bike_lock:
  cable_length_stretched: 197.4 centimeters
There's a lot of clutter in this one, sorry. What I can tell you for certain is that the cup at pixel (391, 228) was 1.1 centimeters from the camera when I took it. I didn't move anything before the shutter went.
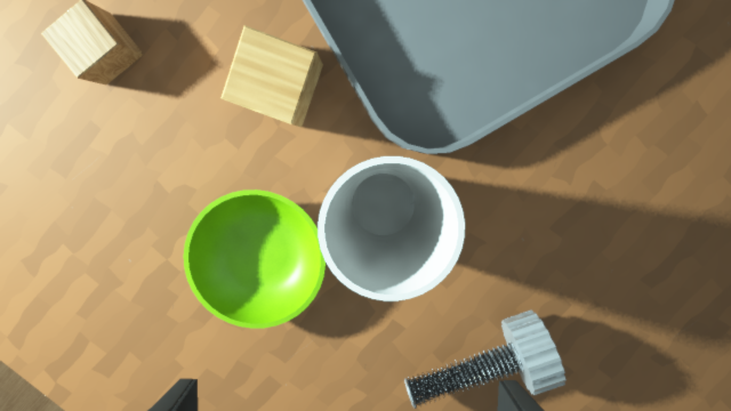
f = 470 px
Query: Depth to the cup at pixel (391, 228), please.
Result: I think there's been a mix-up: it looks like 30.8 centimeters, not 1.1 centimeters.
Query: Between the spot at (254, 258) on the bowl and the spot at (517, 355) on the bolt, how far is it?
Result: approximately 17.8 centimeters
